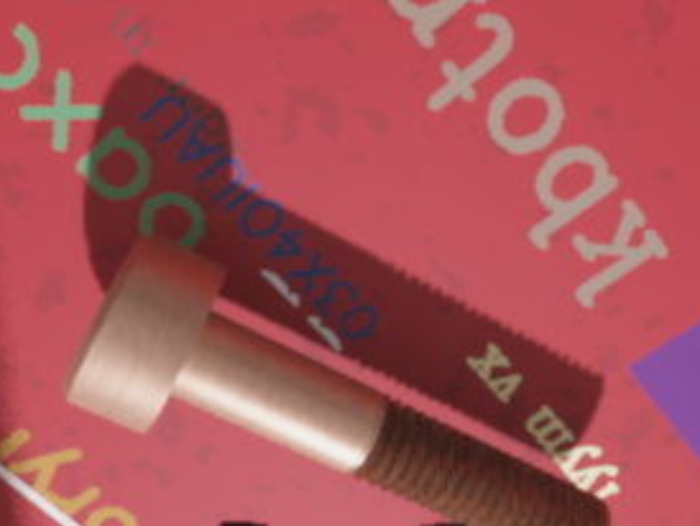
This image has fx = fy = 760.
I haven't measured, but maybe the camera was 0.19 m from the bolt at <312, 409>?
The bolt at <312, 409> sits 0.155 m from the camera.
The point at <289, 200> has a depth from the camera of 0.166 m.
